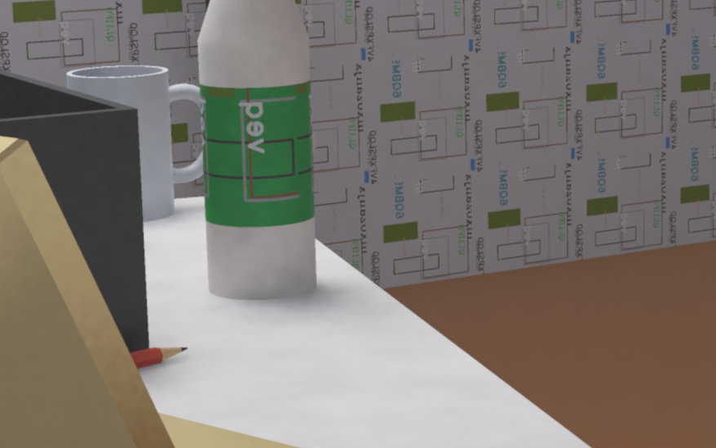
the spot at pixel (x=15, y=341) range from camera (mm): 389
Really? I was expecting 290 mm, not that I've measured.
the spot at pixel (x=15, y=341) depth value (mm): 389
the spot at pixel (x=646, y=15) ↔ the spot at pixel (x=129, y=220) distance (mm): 4336
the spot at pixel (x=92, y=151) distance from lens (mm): 915
